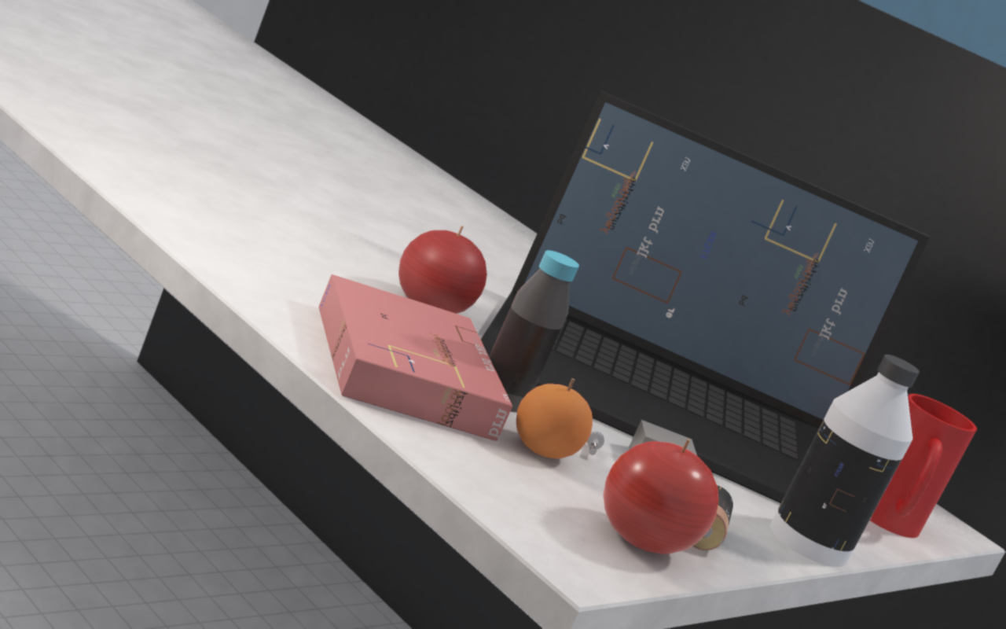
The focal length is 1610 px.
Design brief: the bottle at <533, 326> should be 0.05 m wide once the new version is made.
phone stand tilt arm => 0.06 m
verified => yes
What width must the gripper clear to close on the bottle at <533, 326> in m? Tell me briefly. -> Something like 0.04 meters.
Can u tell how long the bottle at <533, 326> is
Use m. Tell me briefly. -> around 0.12 meters
